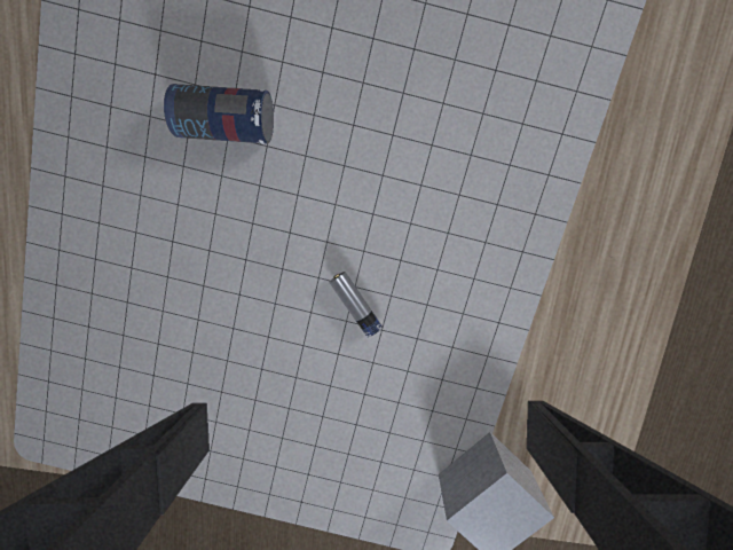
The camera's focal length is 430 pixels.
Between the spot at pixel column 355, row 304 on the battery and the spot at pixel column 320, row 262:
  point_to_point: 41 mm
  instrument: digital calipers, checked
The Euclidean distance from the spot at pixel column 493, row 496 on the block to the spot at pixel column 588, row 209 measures 213 mm.
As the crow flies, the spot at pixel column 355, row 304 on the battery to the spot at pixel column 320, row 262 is 41 mm.
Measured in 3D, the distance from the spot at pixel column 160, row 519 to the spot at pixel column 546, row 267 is 1466 mm.
